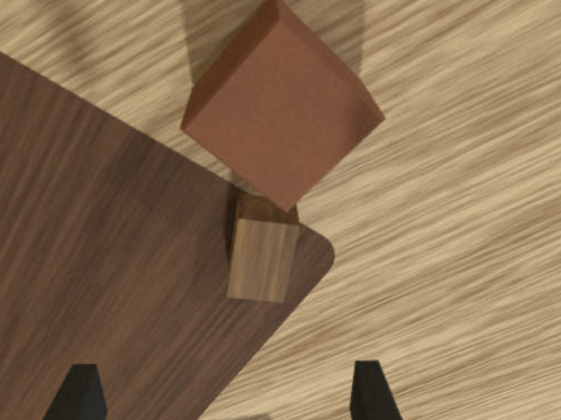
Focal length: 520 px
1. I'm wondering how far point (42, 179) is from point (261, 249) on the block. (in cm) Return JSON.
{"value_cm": 8.4}
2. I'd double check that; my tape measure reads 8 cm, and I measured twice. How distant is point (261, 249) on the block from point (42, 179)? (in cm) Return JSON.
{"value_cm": 8}
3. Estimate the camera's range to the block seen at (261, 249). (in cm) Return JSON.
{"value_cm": 17.8}
